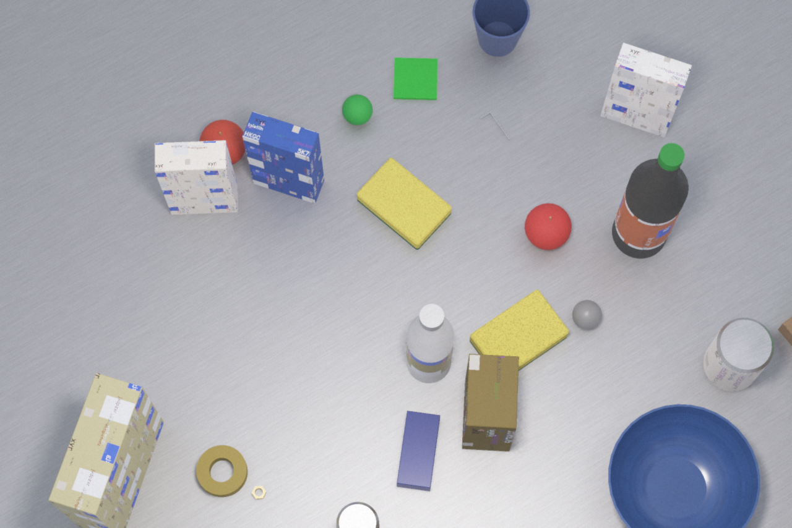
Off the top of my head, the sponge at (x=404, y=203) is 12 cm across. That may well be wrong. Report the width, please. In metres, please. 0.08
